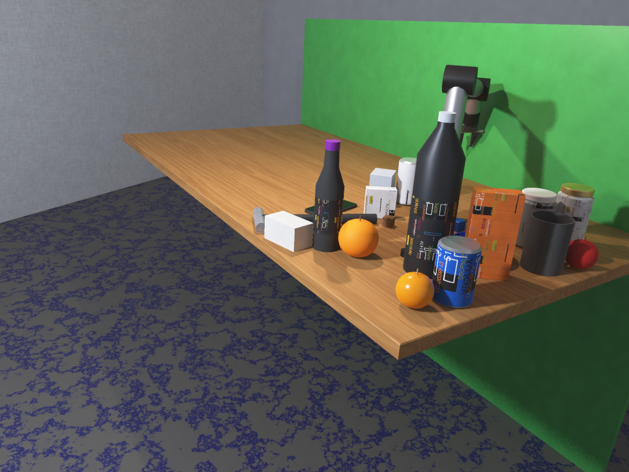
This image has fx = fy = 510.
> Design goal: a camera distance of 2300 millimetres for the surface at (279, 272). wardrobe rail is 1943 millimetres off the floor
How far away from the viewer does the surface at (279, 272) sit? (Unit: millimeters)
2648
